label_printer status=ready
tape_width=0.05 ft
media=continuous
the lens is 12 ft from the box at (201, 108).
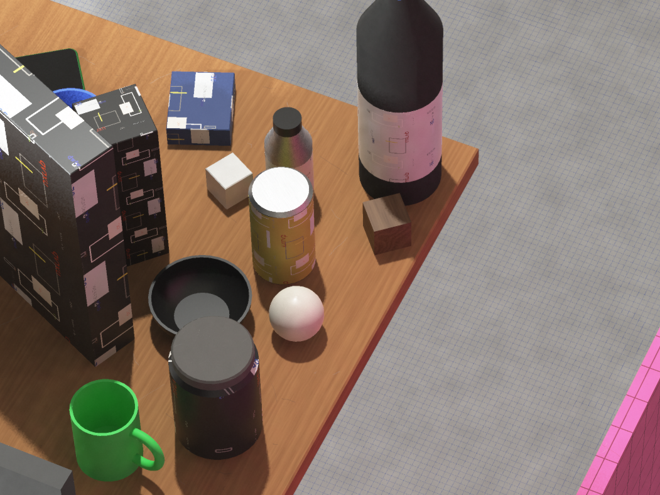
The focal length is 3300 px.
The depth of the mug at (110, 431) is 11 ft.
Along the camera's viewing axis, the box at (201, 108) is 12 ft out.
